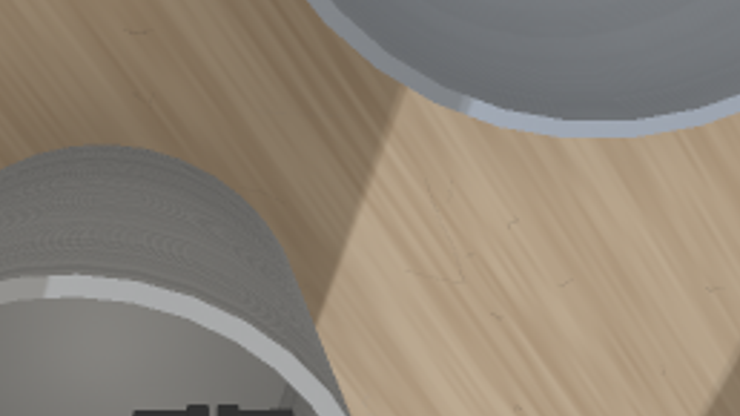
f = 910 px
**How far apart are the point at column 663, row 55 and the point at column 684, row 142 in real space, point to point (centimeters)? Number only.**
3.6

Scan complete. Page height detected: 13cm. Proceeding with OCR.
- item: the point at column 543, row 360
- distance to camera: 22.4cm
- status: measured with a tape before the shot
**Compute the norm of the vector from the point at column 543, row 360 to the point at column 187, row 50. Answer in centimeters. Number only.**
11

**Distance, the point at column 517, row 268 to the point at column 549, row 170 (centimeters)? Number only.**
2.3

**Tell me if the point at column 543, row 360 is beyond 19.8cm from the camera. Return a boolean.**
true

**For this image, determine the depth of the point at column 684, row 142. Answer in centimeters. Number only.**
21.6

